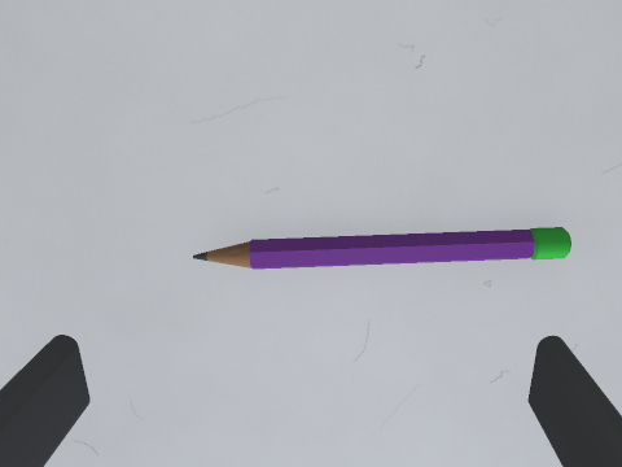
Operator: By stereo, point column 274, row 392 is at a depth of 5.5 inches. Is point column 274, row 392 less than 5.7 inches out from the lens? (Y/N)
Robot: Y.
